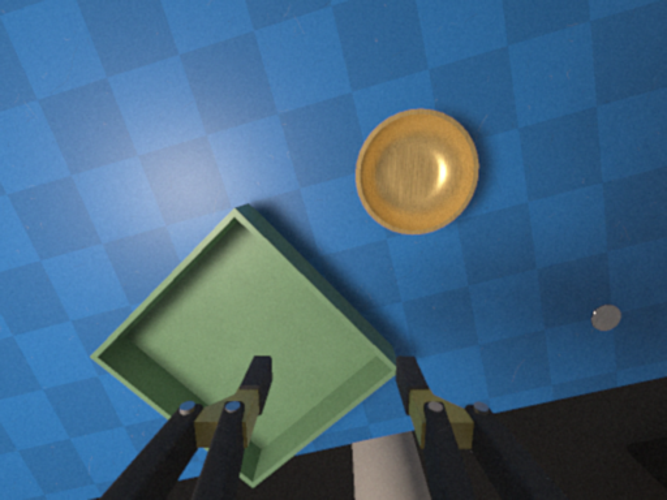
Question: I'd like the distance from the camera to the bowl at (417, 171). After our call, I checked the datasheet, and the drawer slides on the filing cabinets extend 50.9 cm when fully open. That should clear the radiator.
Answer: About 23.3 cm

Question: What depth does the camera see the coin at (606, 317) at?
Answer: About 26 cm

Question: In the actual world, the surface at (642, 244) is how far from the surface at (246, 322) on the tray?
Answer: About 31.7 cm

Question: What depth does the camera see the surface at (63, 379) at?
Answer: About 28.3 cm

